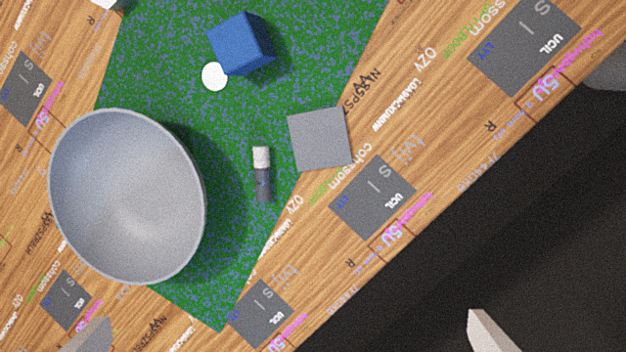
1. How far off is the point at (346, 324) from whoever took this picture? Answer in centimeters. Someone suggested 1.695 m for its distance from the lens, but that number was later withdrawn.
123.6 cm
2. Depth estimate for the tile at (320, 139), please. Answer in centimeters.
38.3 cm
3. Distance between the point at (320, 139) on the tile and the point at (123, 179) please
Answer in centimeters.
21 cm
